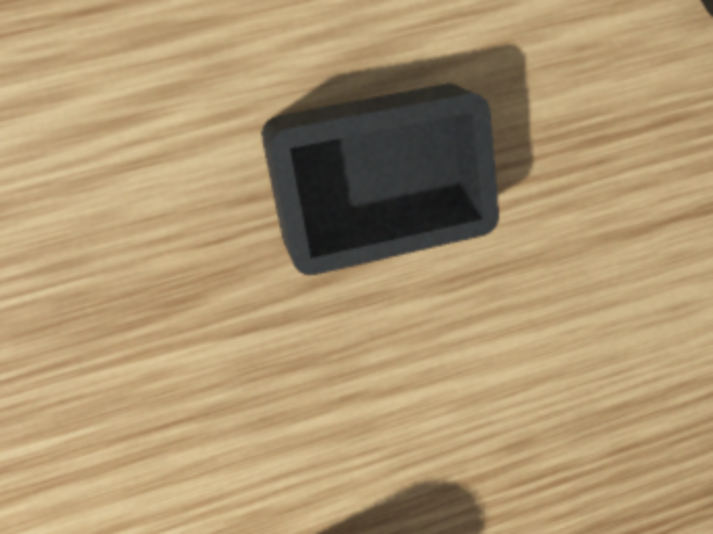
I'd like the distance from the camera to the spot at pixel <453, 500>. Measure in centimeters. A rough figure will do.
About 45 centimeters.
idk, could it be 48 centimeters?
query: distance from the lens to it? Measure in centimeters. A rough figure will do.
About 45 centimeters.
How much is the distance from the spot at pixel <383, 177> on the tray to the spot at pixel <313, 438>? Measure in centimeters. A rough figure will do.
About 14 centimeters.
